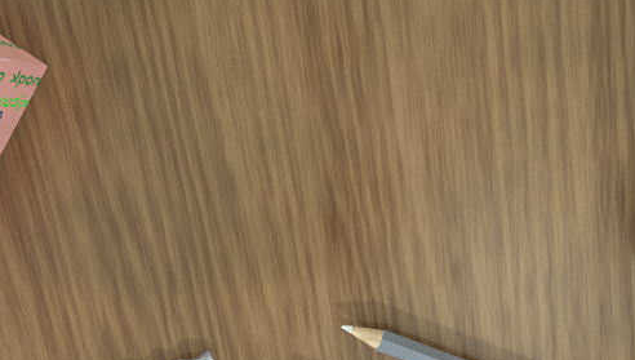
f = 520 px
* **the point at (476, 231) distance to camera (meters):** 0.17
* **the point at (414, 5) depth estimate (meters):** 0.17
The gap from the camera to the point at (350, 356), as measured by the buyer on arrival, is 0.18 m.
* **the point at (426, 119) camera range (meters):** 0.17
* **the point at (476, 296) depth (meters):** 0.17
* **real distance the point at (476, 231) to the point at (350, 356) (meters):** 0.06
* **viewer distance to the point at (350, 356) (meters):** 0.18
